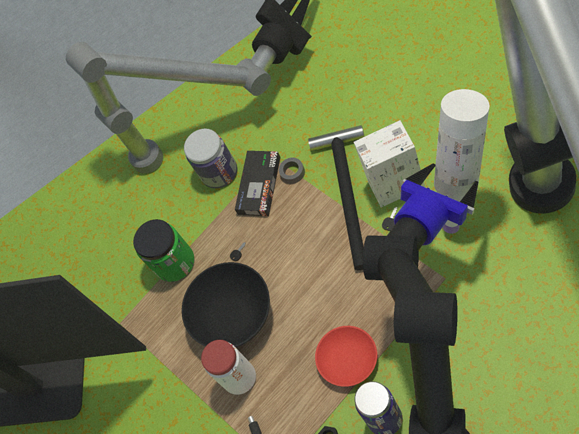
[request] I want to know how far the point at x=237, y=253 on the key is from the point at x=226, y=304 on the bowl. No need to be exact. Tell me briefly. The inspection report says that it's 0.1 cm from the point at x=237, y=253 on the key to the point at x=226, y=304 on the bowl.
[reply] That 0.1 cm doesn't fit this picture. I'd estimate 0.1 meters.
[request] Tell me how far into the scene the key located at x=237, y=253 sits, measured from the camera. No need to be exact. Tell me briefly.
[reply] 1.8 meters or so.
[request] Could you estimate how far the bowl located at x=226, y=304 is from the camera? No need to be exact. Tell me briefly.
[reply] The bowl located at x=226, y=304 sits about 1.8 meters away.
